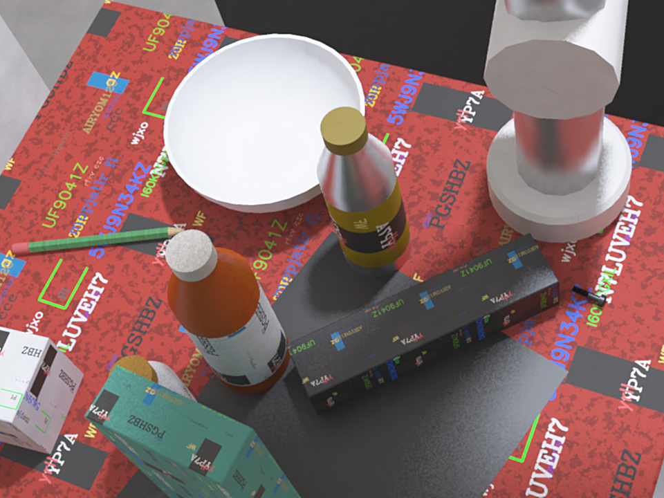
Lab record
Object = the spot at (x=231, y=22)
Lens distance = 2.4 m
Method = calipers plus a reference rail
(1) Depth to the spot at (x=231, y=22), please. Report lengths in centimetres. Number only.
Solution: 240
